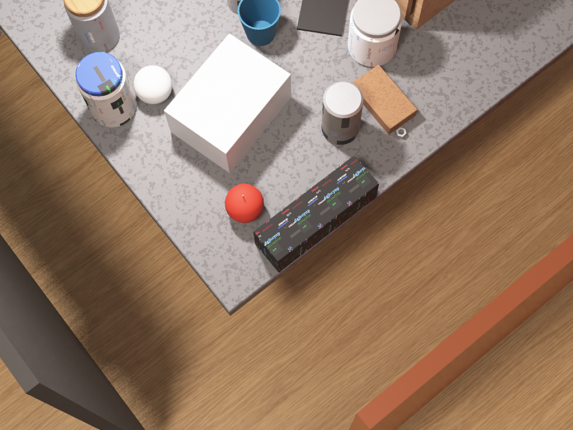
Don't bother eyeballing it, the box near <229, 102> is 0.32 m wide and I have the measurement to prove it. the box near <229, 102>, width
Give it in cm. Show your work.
True size = 32.0 cm (given)
There's nothing to calculate: the width is 32.0 cm.
